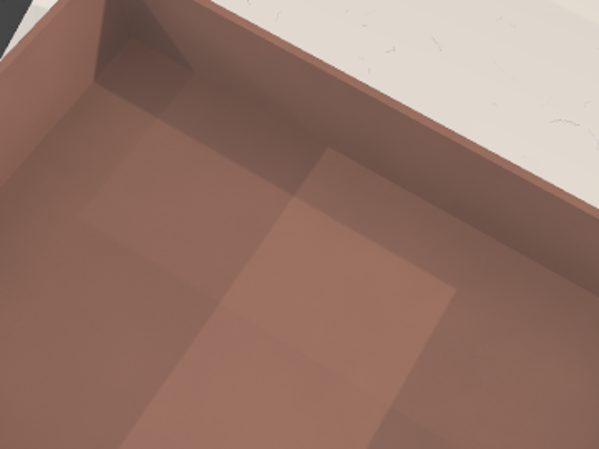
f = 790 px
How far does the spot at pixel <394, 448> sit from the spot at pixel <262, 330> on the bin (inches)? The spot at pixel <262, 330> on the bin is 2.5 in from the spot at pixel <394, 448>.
2.5
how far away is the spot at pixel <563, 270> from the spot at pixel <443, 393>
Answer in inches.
2.7
